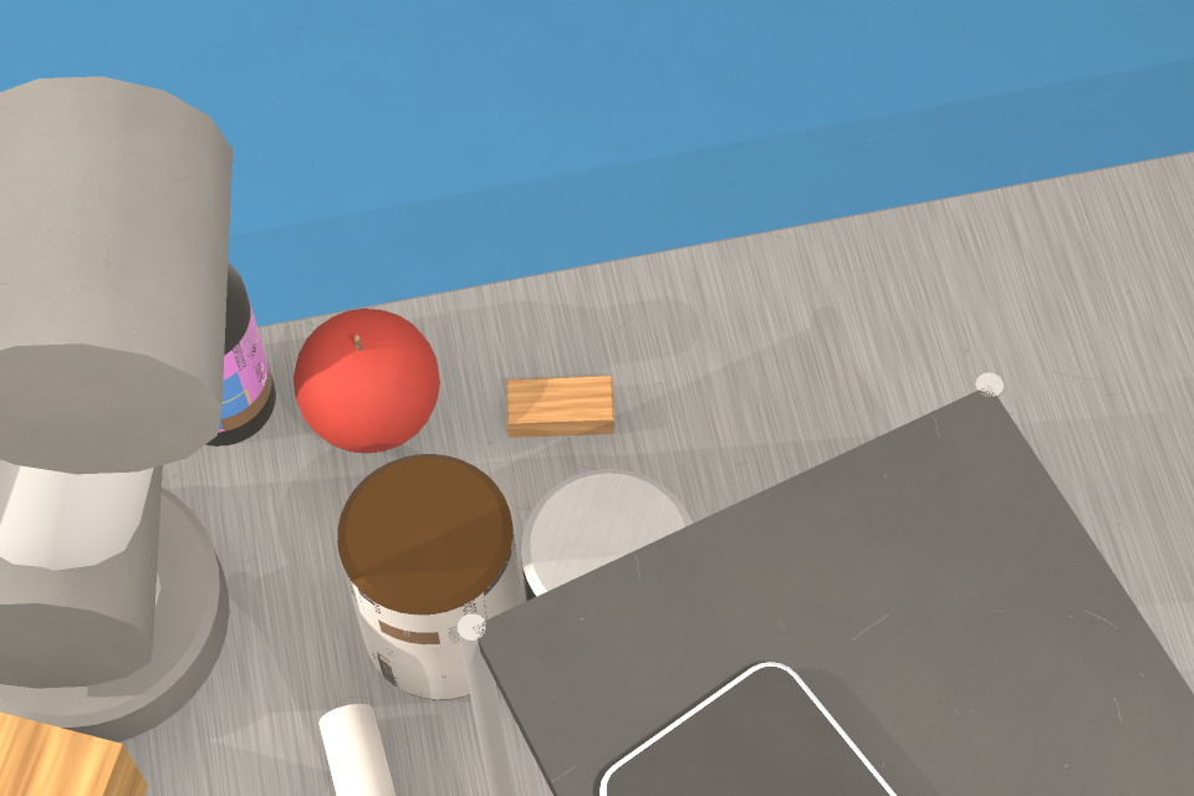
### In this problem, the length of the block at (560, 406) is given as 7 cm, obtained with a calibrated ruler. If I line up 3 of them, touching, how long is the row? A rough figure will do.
That would be 21 cm.

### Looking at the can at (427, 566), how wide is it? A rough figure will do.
10 cm

